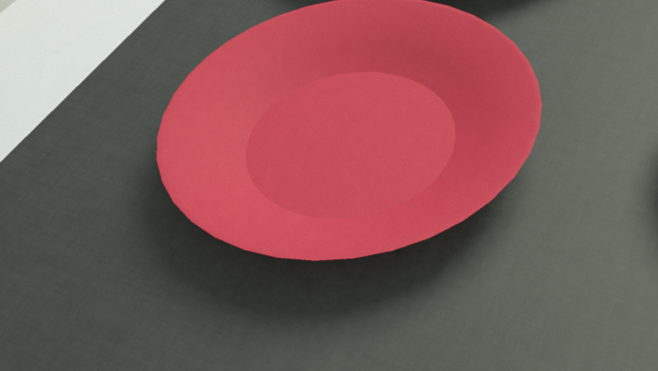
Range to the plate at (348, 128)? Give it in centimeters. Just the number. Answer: 45.3
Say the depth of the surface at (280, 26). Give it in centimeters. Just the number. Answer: 49.5
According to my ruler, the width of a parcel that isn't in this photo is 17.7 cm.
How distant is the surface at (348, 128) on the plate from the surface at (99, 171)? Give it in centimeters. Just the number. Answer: 13.7
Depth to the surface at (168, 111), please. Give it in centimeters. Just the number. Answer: 45.4
